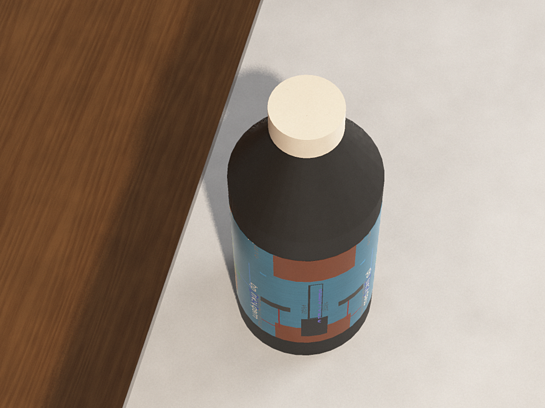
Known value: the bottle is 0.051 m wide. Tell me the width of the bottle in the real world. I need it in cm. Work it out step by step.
Real size = 5.1 cm (as stated)
There's nothing to calculate: the width is 5.1 cm.
